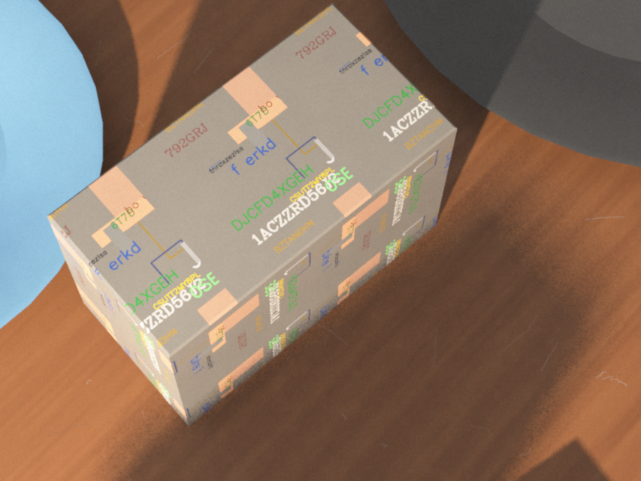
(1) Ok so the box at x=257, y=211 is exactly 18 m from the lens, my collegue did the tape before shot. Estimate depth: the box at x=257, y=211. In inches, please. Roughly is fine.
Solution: Roughly 18 in. The 18 m figure must have the wrong number or unit.
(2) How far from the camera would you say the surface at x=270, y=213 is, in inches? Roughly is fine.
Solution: 18 in.
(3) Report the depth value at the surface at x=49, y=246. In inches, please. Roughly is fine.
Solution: 21 in.
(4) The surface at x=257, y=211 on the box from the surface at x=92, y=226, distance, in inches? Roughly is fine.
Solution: 2 in.
